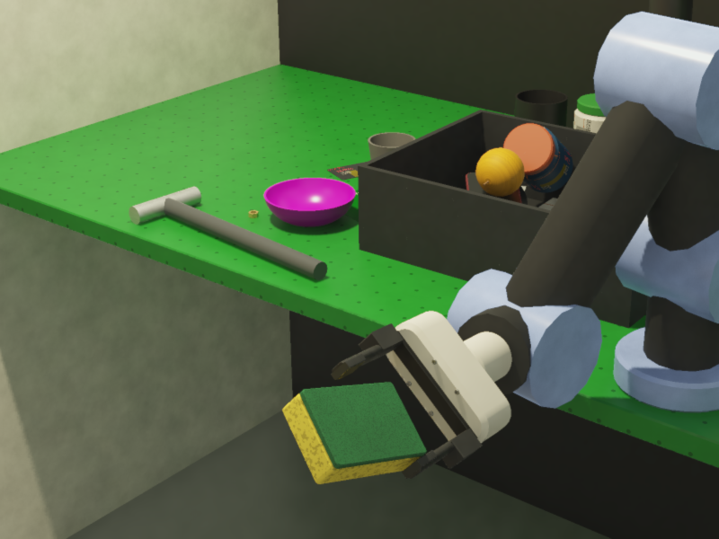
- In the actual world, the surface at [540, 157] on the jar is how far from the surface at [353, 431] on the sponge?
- ~776 millimetres
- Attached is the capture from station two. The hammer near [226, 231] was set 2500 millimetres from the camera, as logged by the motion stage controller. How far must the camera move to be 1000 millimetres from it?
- 1500 millimetres
